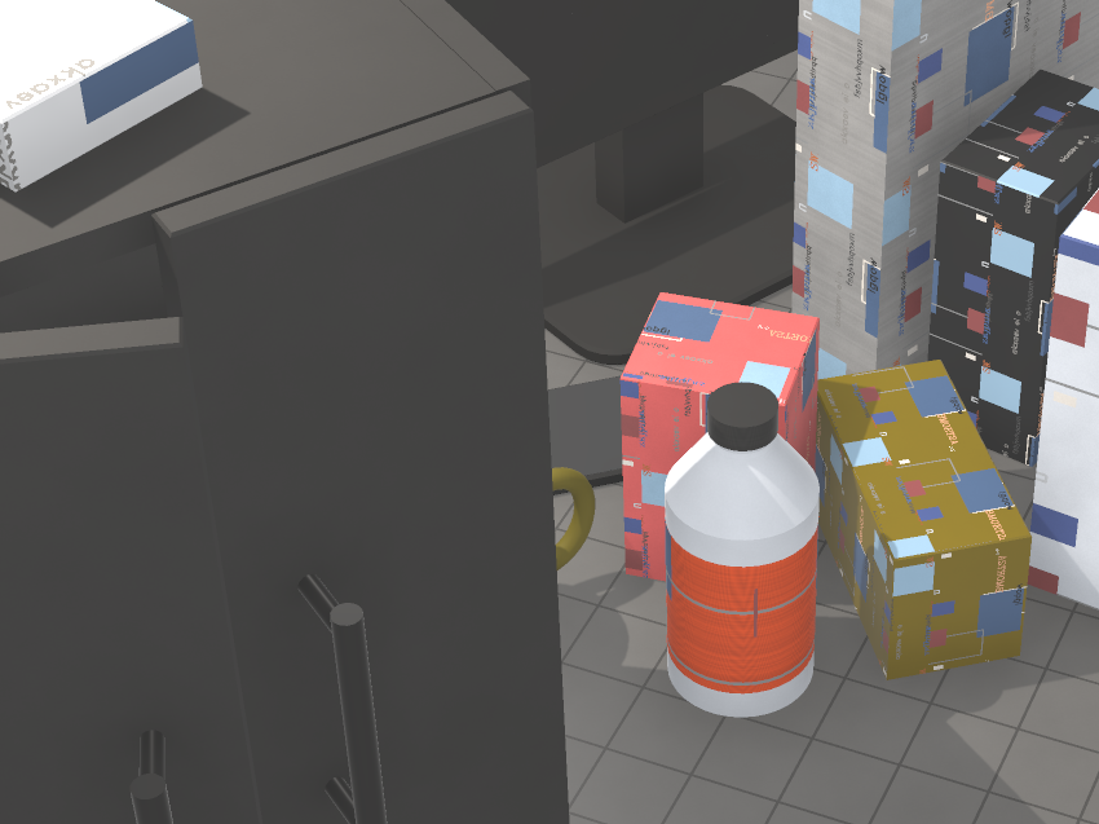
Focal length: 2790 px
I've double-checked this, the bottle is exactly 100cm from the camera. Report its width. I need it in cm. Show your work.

Depth = 100.0 cm (given)
Endpoints: (666, 549), (816, 549)
Size in pixels = 816 - 666 = 150 px
Actual size = depth · size in pixels / focal length = 100.0 · 150 / 2790 = 5.4 cm
